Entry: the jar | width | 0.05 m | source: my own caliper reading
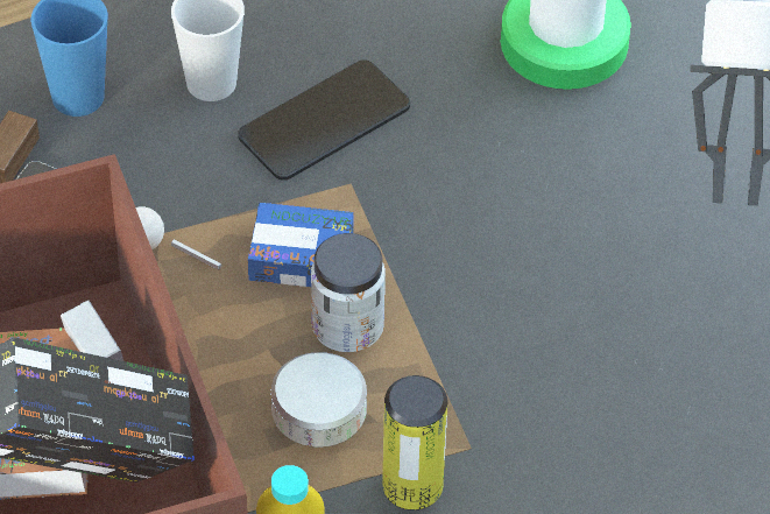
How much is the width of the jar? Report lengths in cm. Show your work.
Actual size ≈ 5.0 cm (given)
There's nothing to calculate: the width is 5.0 cm.
